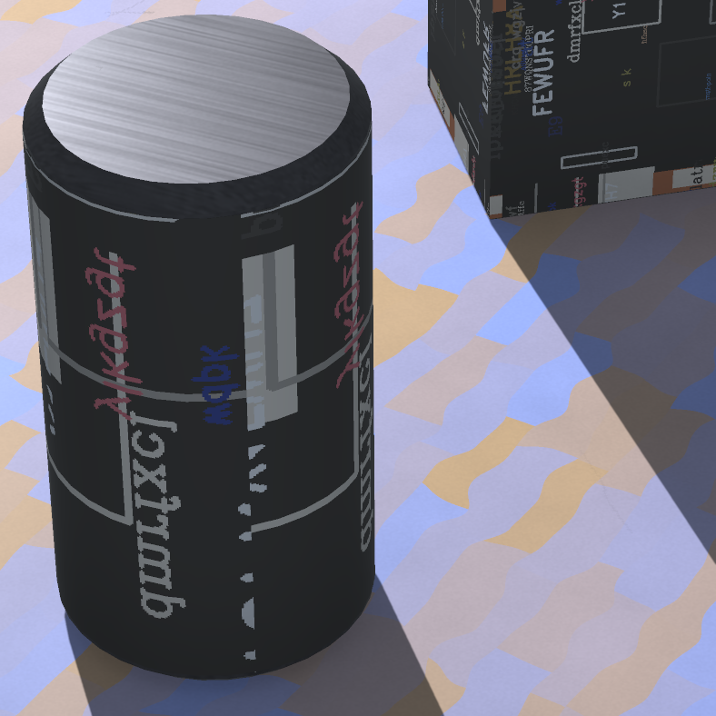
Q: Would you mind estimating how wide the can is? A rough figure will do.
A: ~0.06 m.
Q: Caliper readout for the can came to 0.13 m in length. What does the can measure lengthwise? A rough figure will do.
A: 0.13 m.
